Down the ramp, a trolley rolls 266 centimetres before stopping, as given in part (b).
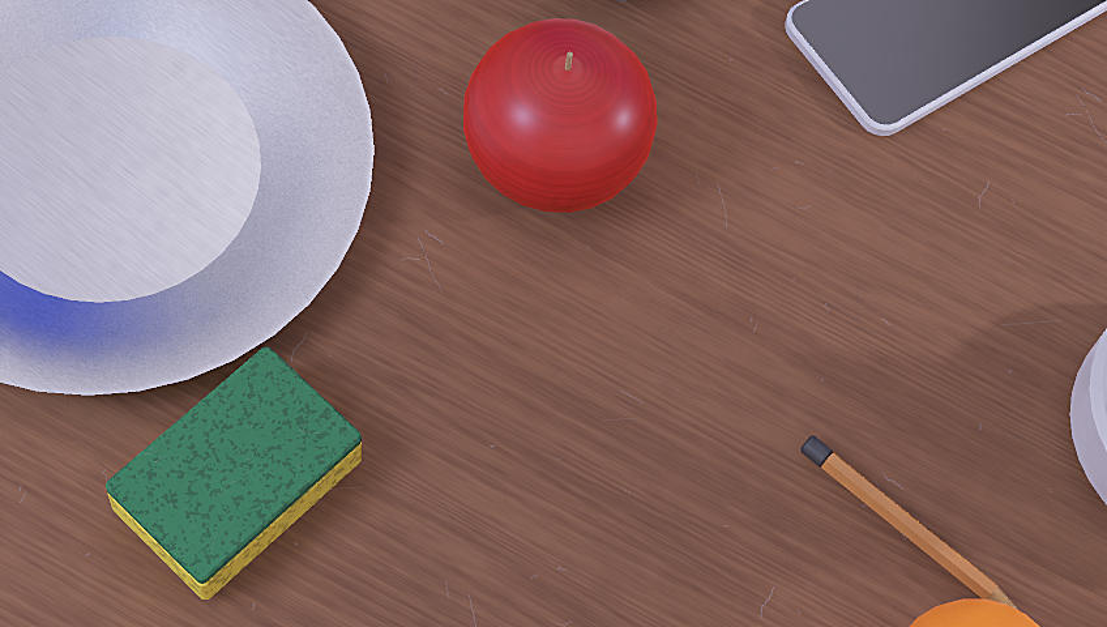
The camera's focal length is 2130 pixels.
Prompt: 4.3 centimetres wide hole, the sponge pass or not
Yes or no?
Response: no

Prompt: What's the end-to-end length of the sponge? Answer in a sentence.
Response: The overall length of the sponge works out to 9 centimetres.

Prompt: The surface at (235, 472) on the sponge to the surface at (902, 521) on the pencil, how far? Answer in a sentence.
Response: The vector from the surface at (235, 472) on the sponge to the surface at (902, 521) on the pencil has a length of 27.2 centimetres.

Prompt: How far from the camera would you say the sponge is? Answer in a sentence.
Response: The depth at the sponge is 83.9 centimetres.

